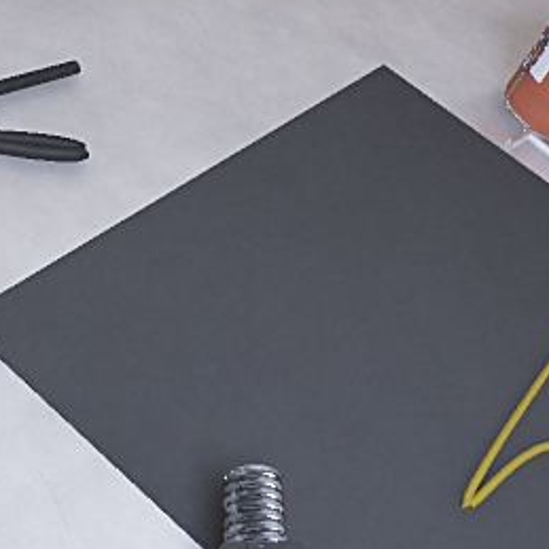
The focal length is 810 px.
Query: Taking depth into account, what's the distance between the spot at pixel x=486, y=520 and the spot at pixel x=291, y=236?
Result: 15 cm
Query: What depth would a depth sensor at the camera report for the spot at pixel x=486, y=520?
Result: 31 cm
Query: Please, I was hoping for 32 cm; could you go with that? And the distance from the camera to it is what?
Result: 31 cm
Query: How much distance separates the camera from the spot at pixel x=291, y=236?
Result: 38 cm
